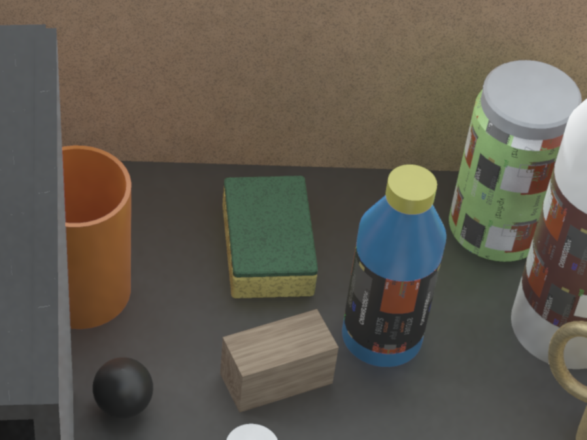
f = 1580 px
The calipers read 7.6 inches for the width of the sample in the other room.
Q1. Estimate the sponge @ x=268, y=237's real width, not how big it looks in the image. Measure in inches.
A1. 2.4 inches

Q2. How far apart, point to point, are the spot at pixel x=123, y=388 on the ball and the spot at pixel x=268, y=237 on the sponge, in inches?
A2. 6.6 inches

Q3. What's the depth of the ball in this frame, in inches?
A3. 39.7 inches

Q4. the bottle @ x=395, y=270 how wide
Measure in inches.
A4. 2.1 inches

